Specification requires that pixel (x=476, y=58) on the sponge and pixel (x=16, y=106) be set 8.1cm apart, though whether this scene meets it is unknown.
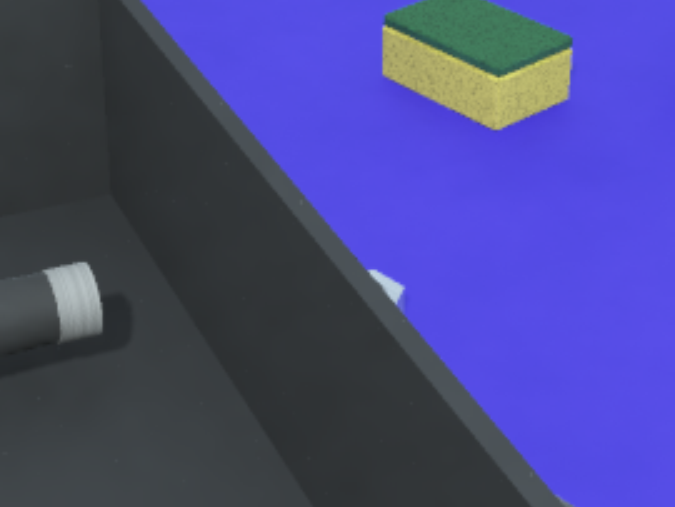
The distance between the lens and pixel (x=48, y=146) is 82.3cm.
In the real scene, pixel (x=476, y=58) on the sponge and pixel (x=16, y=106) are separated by 24.2cm, point to point.
